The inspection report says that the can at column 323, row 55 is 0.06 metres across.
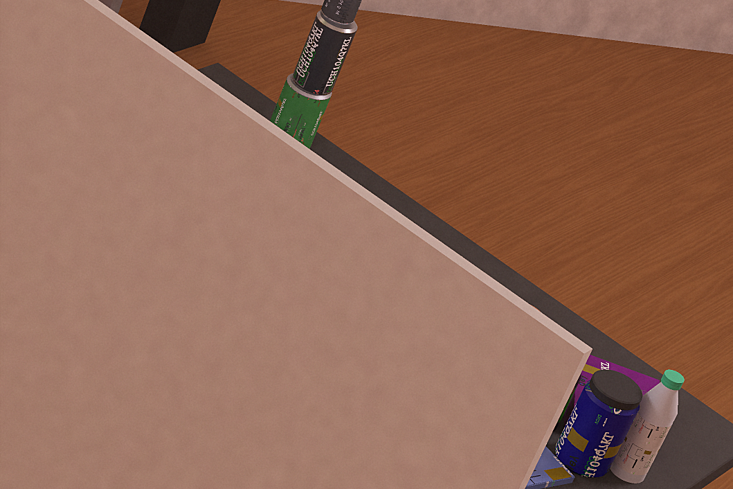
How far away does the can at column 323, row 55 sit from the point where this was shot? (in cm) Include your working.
Physical size = 6.0 cm (given)
Endpoints: (304, 45), (344, 61)
Size in pixels = √((344 - 304)² + (61 - 45)²) = 43 px
Focal length ≈ 2870 px
Distance from the camera = focal length · physical size / size in pixels = 2870 · 6.0 / 43 = 400.5 cm
